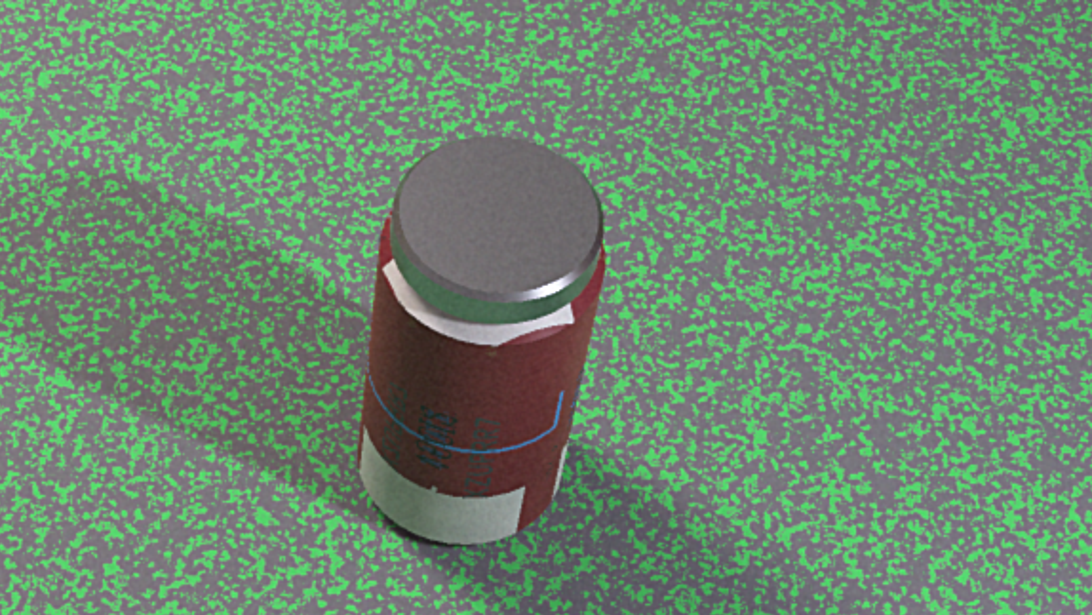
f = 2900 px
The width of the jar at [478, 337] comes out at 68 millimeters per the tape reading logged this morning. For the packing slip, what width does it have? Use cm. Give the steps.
Physical size ≈ 6.8 cm (as stated)
So the width is 6.8 cm.
